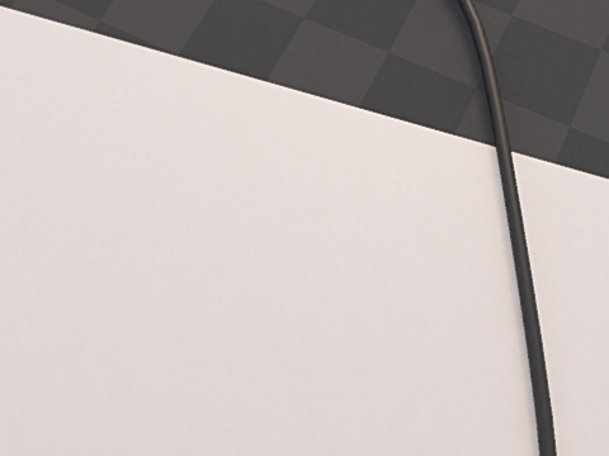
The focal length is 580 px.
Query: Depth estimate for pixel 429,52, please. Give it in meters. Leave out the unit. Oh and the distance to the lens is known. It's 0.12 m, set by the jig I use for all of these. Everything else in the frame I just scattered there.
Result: 0.12
